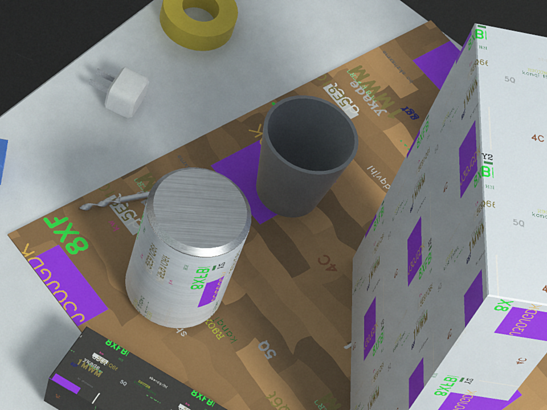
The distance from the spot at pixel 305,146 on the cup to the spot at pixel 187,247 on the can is 210mm.
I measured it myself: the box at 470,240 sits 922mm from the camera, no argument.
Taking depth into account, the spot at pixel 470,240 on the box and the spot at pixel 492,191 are 34mm apart.
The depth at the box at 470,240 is 922mm.
